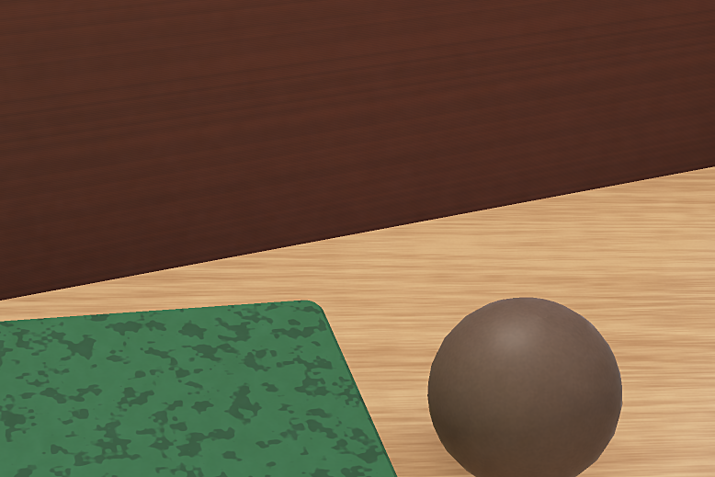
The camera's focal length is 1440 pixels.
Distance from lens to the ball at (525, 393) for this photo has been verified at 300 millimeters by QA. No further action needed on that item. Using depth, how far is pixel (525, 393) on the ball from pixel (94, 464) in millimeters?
91
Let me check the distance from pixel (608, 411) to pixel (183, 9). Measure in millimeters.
137
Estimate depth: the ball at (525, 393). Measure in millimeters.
300
